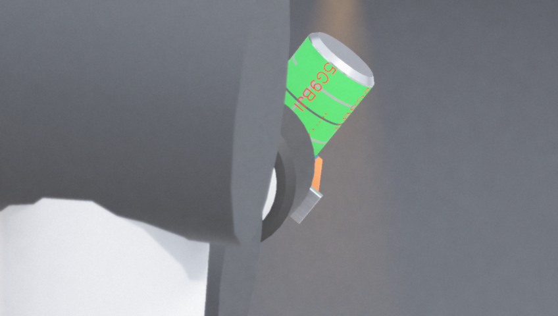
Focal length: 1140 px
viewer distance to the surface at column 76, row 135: 33 cm
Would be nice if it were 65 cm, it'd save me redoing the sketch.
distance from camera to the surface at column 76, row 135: 33 cm
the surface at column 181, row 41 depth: 32 cm
